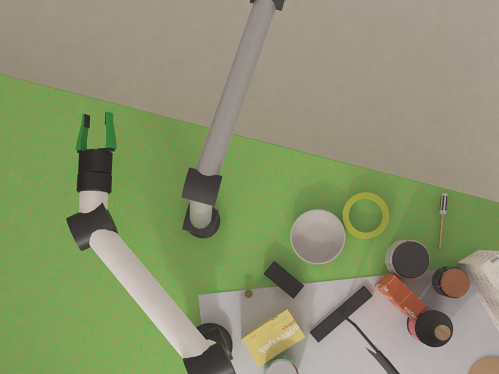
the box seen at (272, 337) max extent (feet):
0.4
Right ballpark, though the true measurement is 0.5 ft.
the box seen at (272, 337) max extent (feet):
0.5
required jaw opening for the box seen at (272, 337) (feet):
0.3
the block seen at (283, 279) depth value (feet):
12.3
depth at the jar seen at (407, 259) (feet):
11.9
